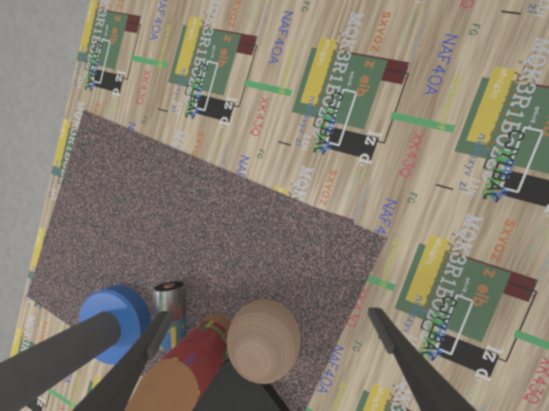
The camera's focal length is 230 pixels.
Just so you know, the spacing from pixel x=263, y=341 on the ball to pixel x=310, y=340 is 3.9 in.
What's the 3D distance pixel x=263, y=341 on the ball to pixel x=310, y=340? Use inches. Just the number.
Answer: 3.9
